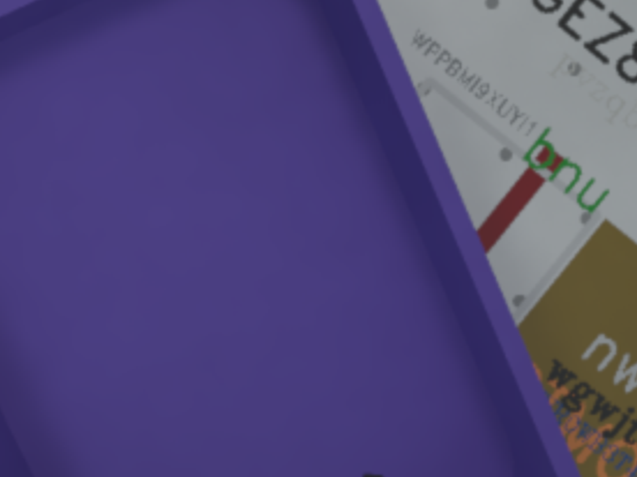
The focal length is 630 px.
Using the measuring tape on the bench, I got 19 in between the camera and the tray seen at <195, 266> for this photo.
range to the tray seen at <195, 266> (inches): 19
